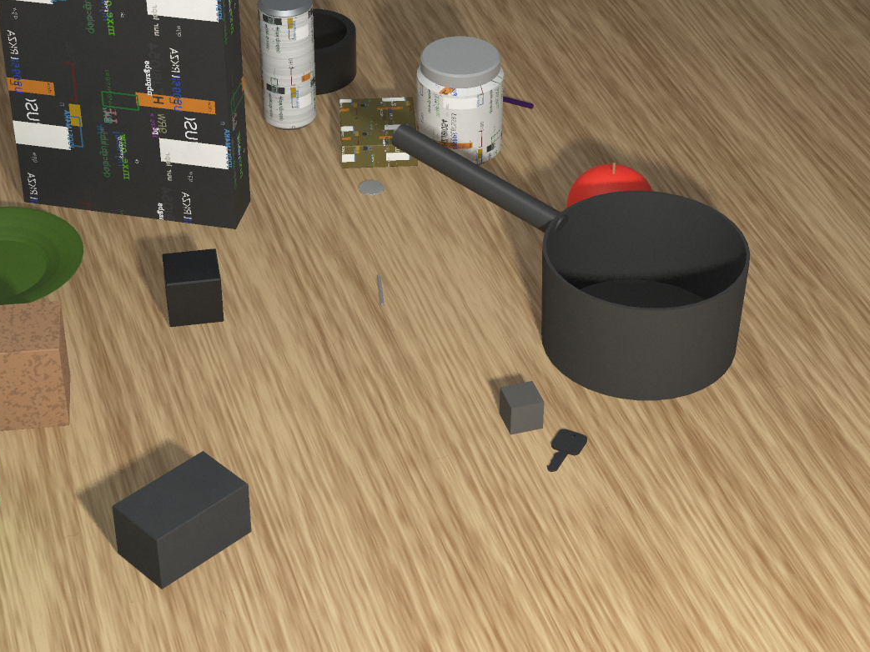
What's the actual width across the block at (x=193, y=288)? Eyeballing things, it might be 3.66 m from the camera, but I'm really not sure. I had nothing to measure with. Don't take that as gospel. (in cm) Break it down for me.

Distance ≈ 170.5 cm
Endpoints: (165, 290), (220, 284)
Span in the image = sqrt((220 - 165)^2 + (290 - 284)^2) = 55 px
Focal length ≈ 2000 px
Physical span = distance * span in the image / focal length = 170.5 * 55 / 2000 = 4.7 cm
